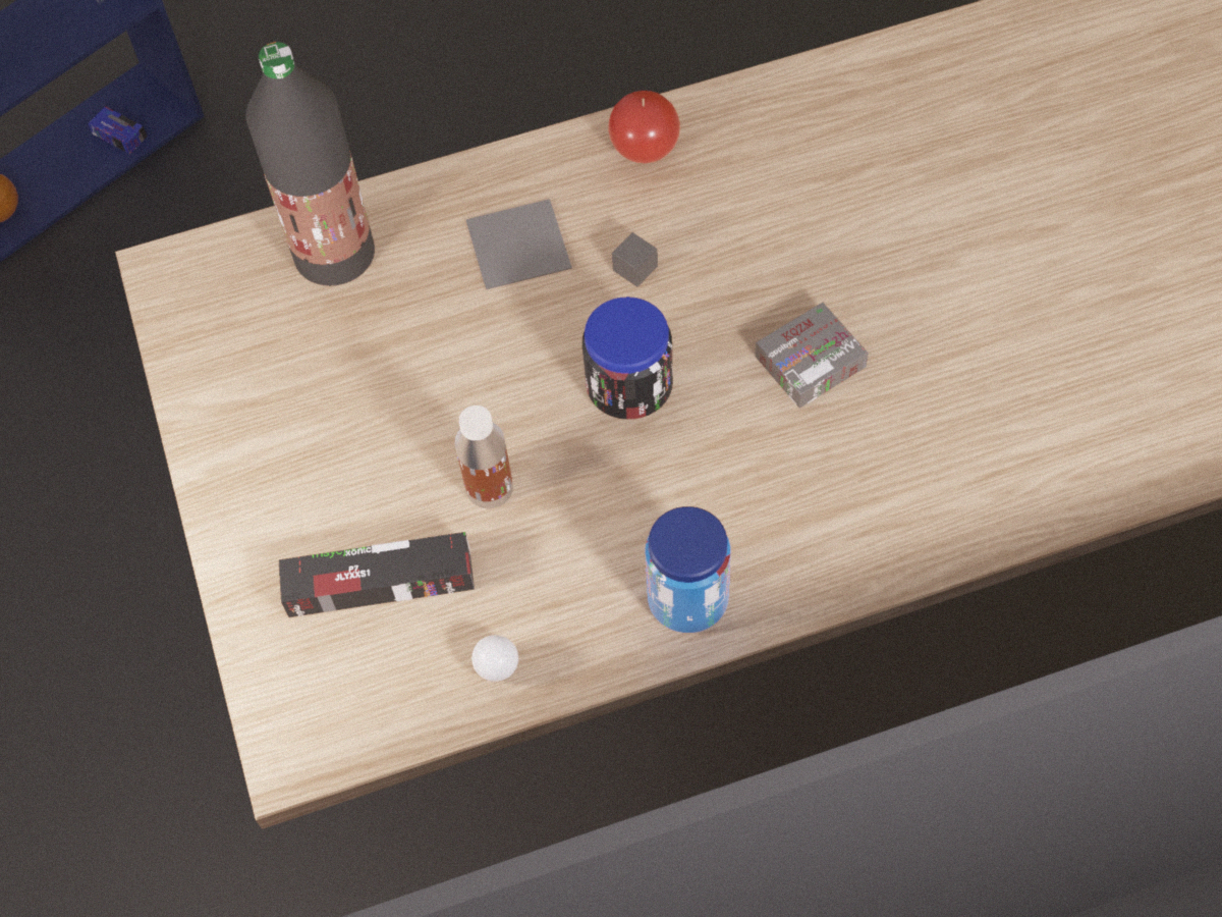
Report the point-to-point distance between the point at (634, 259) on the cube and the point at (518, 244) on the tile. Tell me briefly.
Just about 0.14 metres.
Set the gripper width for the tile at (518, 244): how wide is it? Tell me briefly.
0.09 metres, roughly.
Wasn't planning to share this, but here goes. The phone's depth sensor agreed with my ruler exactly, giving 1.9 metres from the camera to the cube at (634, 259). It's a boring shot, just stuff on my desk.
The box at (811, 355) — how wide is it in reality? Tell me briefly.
0.09 metres
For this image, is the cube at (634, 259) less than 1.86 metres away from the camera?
No.
